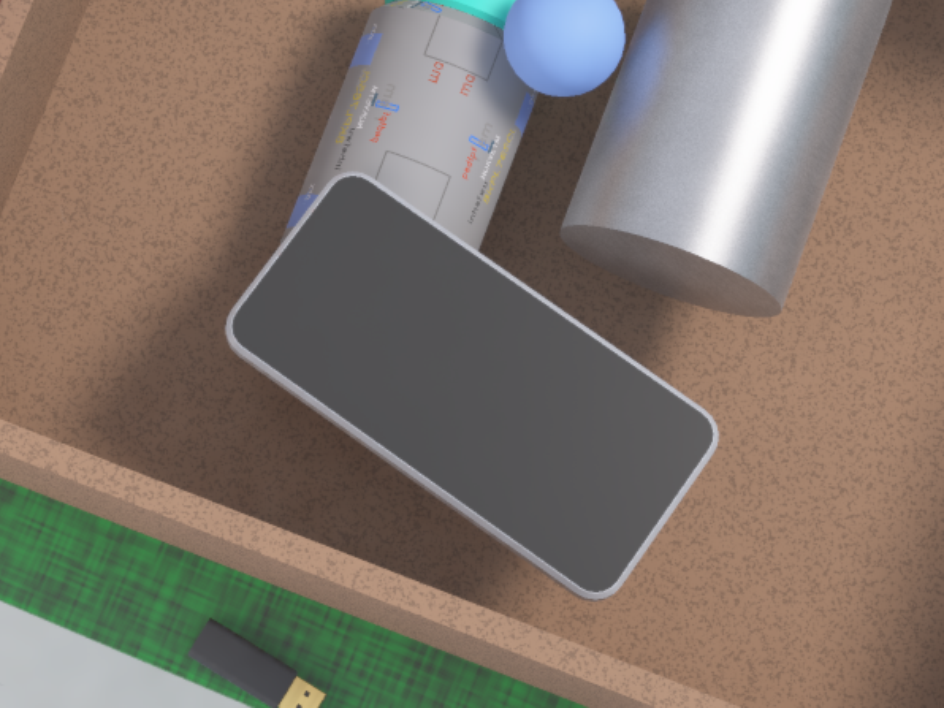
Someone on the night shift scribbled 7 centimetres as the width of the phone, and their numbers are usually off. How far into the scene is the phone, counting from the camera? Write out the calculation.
Real span ≈ 7.4 cm
Opposite edges: (406, 476), (536, 293)
Apparent span = √((536 − 406)² + (476 − 293)²) = 224 px
Focal length ≈ 2820 px
Depth = focal length × real span ÷ apparent span = 2820 × 7.4 ÷ 224 = 93.2 cm
